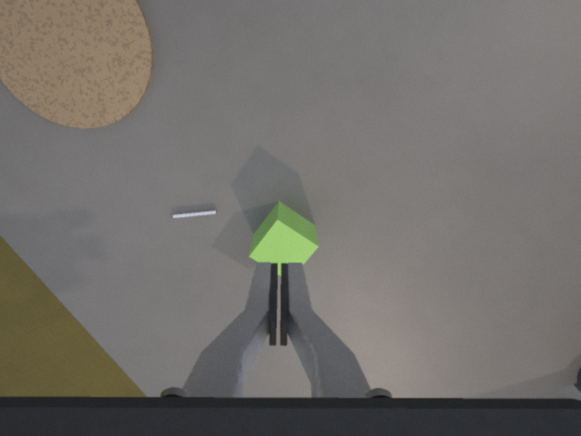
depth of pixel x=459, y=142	9.6 inches
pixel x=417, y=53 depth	8.7 inches
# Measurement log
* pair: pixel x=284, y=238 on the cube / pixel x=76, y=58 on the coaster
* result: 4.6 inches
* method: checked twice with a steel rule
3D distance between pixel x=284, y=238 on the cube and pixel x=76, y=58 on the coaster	4.6 inches
